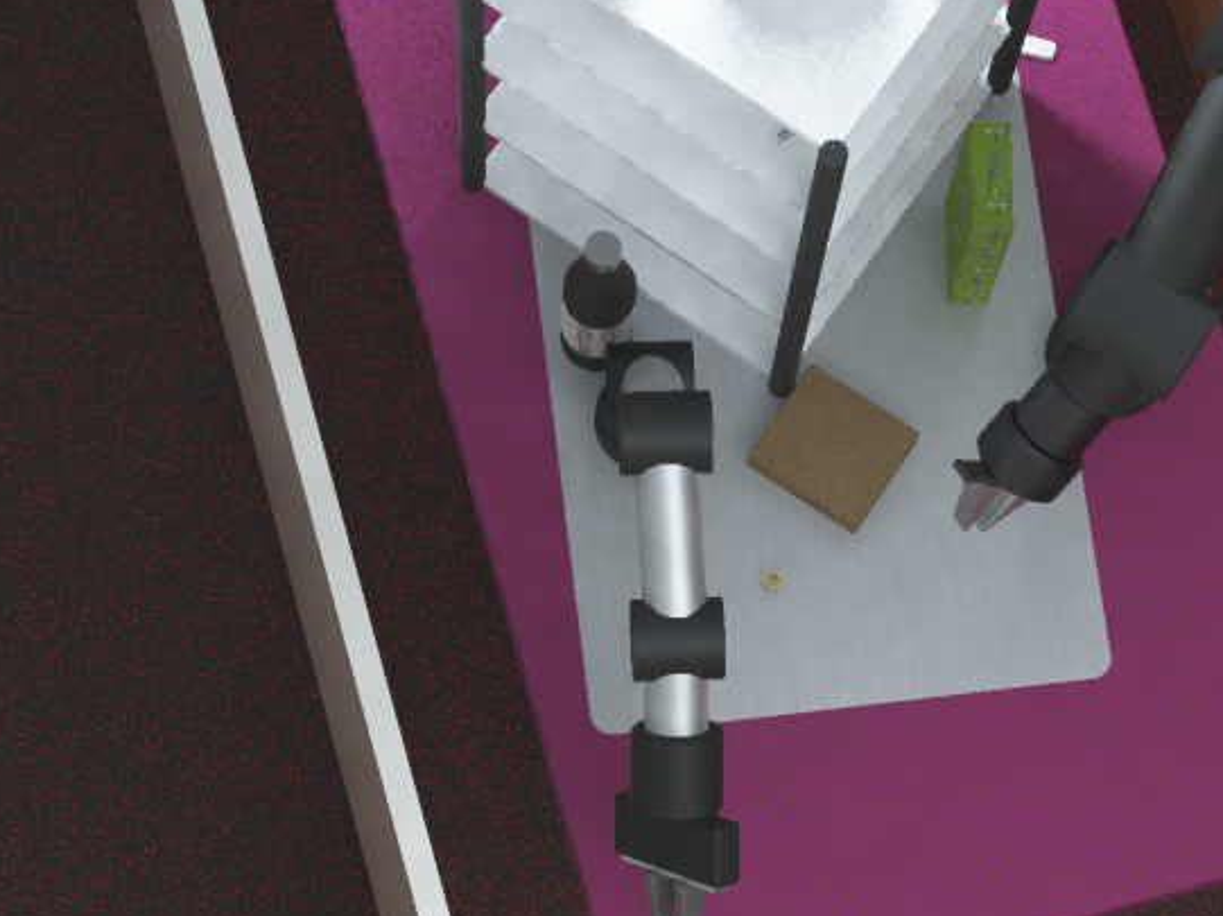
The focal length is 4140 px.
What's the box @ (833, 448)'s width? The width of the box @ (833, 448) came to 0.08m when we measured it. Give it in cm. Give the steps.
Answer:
Physical size = 8.0 cm (given)
There's nothing to calculate: the width is 8.0 cm.
